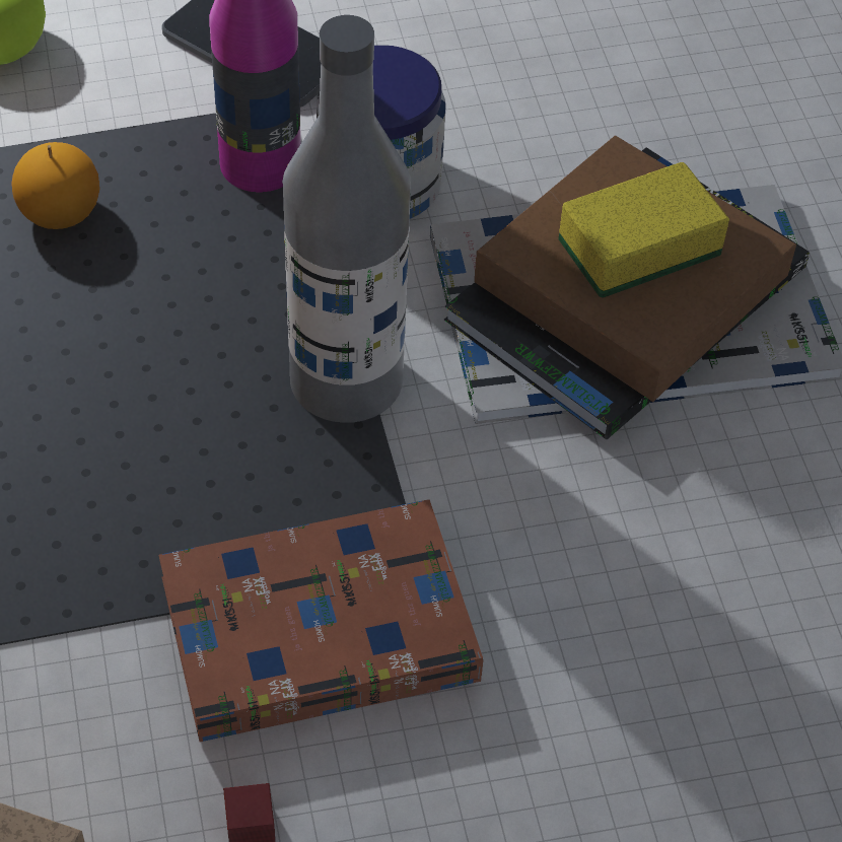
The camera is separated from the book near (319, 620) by 114.5 centimeters.
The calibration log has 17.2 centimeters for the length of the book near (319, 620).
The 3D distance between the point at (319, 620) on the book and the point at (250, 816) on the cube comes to 13.2 centimeters.
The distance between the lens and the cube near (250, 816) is 107.3 centimeters.
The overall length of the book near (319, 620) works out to 17.2 centimeters.
